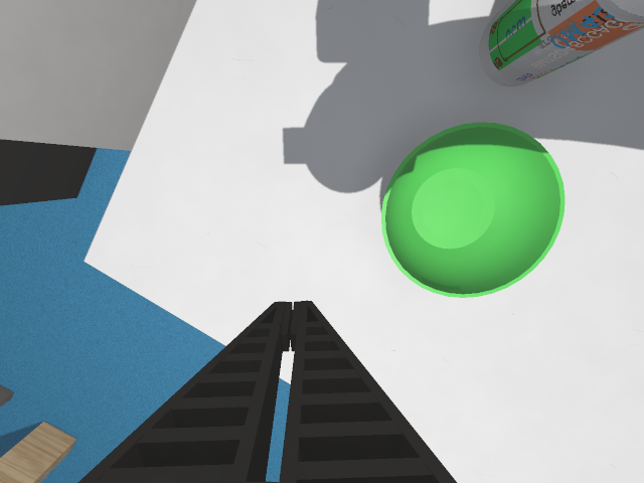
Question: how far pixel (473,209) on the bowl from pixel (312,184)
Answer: Pixel (473,209) on the bowl and pixel (312,184) are 135 mm apart.

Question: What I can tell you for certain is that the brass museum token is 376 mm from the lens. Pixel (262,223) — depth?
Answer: Measured from the camera, pixel (262,223) is 260 mm away.

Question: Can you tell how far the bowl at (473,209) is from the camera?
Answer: Relative to the camera, the bowl at (473,209) sits at a depth of 240 mm.

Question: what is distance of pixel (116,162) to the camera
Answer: Relative to the camera, pixel (116,162) sits at a depth of 1163 mm.

